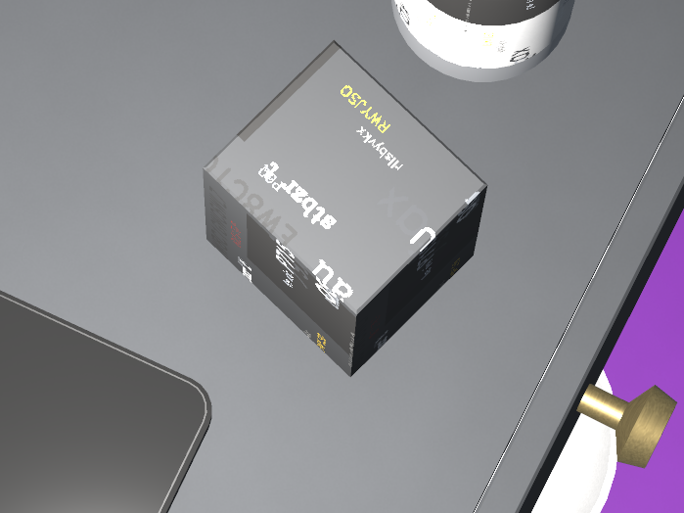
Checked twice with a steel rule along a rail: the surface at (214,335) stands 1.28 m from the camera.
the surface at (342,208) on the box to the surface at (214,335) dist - 0.09 m
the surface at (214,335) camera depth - 1.28 m
